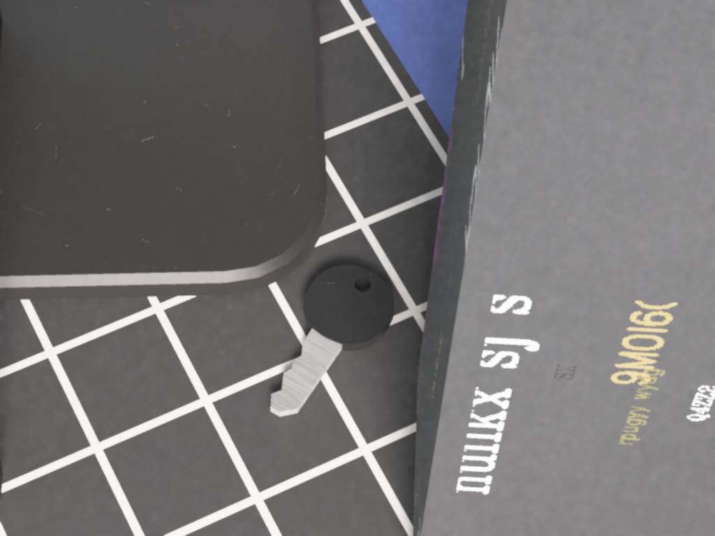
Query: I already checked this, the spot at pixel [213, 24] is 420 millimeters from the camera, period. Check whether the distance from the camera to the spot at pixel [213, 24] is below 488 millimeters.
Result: Yes.
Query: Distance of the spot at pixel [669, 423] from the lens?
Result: The camera is 298 millimeters from the spot at pixel [669, 423].
